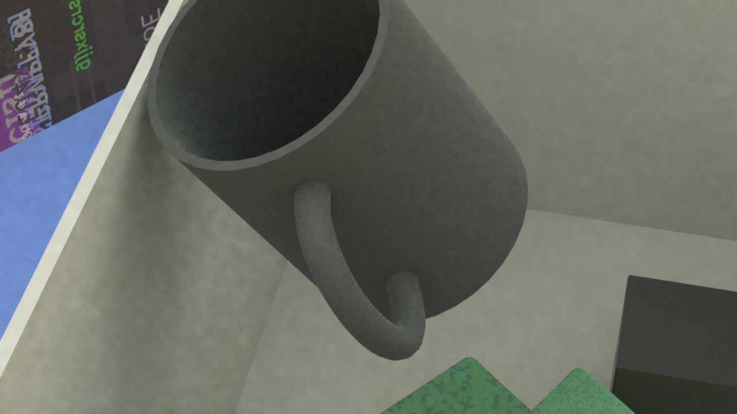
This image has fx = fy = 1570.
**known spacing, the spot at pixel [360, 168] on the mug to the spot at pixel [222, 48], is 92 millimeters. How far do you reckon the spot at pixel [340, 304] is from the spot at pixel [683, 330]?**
Straight line: 267 millimeters.

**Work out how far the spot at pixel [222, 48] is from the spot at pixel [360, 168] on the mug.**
From what you told me, 92 millimeters.

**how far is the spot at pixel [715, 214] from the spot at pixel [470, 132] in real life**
326 millimeters

